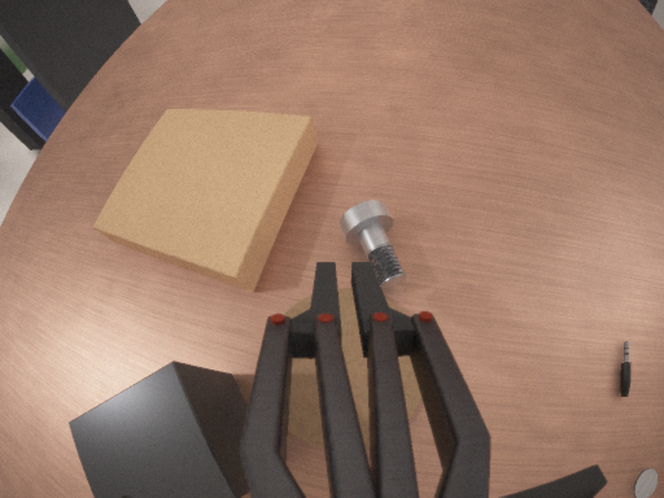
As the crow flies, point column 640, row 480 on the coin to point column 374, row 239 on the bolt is 23.8 centimeters.
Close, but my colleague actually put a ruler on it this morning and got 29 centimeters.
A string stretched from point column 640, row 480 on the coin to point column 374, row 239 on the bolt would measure 29 centimeters.
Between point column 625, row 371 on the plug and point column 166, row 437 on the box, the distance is 30.5 centimeters.
